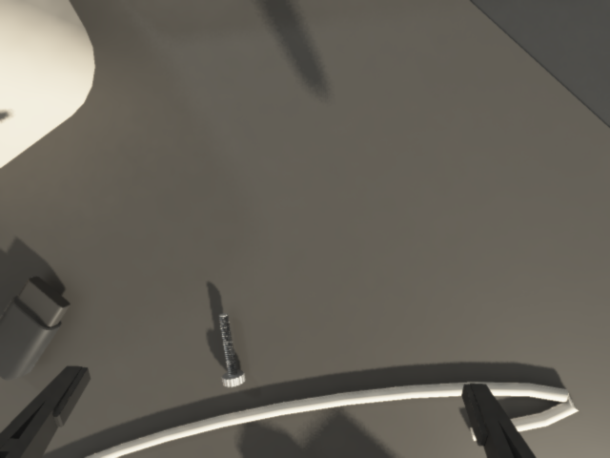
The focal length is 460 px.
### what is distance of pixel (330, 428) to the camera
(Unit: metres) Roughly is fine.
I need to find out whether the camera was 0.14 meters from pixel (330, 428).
around 0.19 meters

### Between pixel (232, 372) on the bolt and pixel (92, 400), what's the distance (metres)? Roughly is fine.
around 0.07 meters

